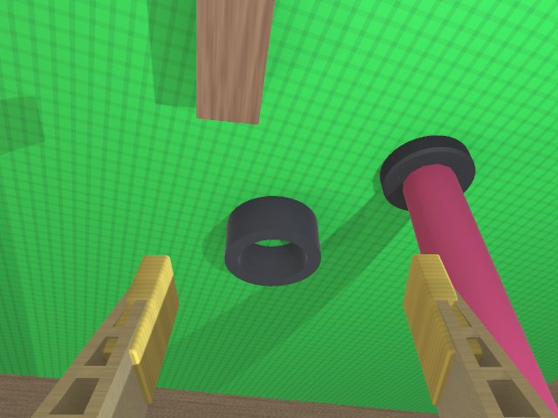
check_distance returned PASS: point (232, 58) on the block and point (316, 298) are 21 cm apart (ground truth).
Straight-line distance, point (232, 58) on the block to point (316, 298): 21 cm.
